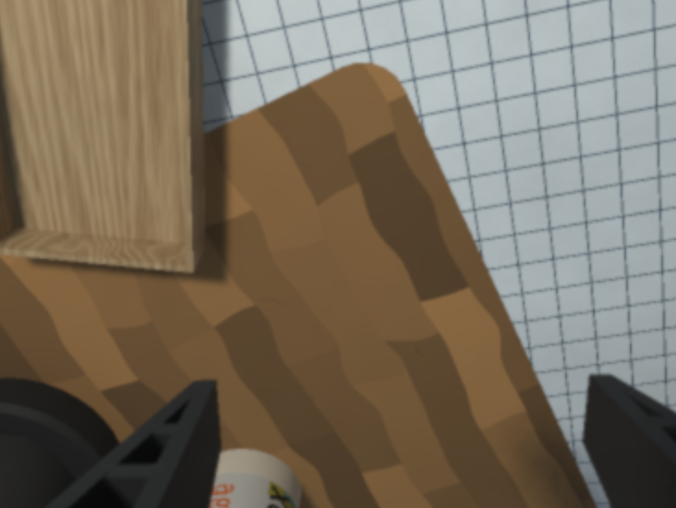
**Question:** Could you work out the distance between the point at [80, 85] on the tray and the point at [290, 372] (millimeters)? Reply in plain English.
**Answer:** approx 145 mm

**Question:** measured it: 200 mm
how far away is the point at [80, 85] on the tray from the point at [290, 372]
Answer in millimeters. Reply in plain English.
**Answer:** I get 200 mm.

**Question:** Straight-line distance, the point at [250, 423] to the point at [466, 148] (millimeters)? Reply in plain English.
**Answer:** It comes to 221 mm.

